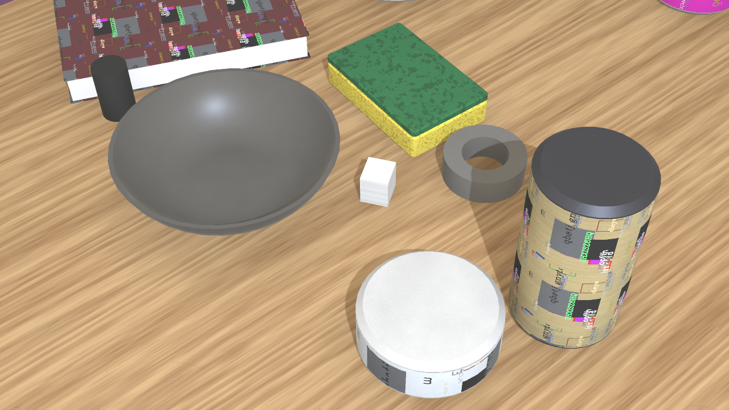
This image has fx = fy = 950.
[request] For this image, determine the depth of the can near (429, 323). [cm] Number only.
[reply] 53
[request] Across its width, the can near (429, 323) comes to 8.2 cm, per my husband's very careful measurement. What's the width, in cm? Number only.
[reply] 8.2
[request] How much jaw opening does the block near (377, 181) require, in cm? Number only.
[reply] 2.4
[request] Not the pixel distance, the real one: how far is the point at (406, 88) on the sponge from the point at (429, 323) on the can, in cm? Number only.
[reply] 20.9
